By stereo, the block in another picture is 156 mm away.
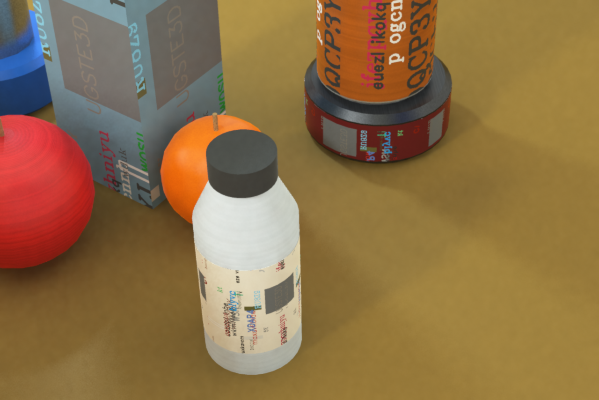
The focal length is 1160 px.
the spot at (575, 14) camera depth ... 772 mm
